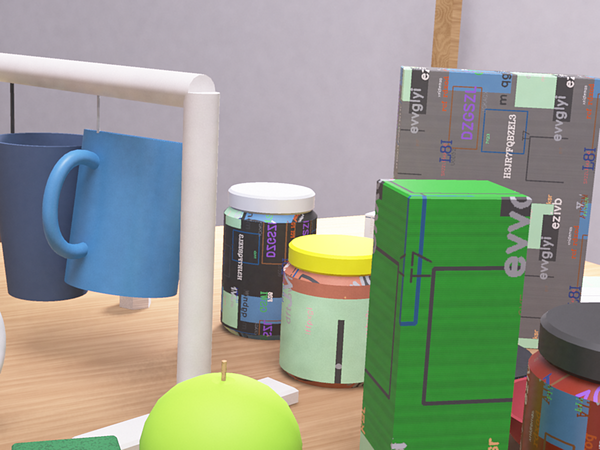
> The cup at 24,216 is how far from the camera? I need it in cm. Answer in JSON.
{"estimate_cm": 67.7}
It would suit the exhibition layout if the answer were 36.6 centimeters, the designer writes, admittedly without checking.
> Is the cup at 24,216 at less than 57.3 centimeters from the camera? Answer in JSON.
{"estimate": false}
